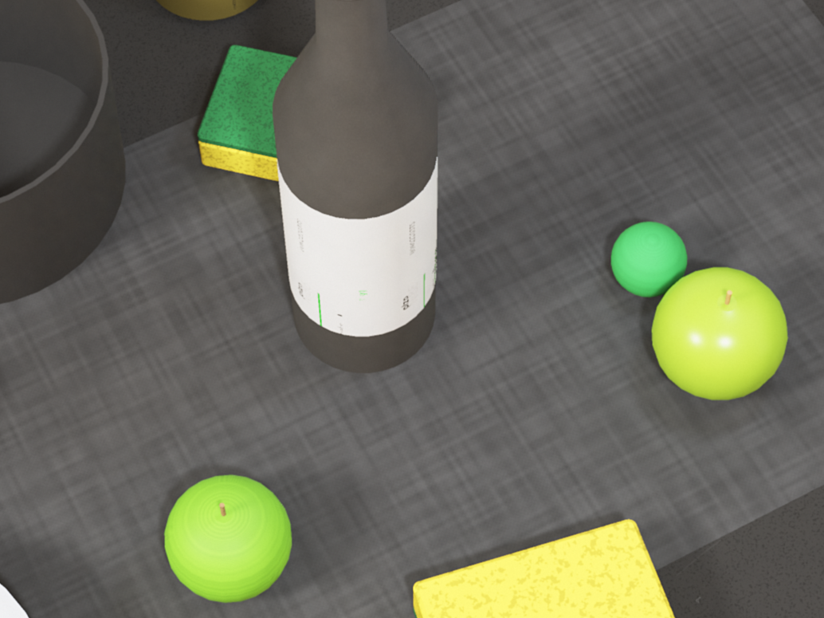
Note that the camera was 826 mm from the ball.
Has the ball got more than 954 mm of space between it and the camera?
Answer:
no
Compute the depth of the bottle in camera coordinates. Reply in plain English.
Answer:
718 mm.
